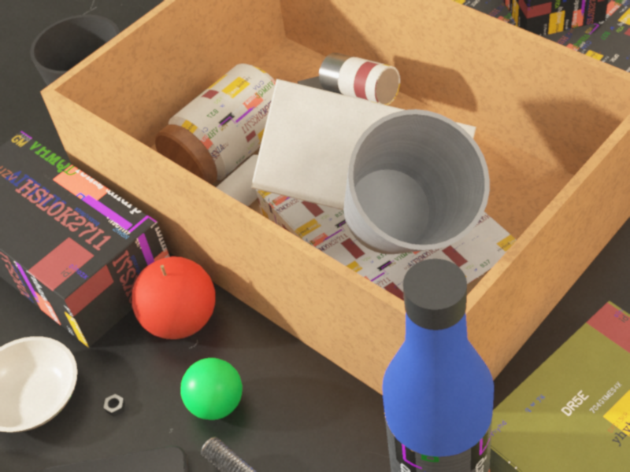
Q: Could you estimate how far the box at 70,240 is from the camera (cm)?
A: 73.6 cm from the camera.
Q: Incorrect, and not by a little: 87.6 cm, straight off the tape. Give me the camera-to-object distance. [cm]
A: The camera is 87.6 cm from the box at 70,240.
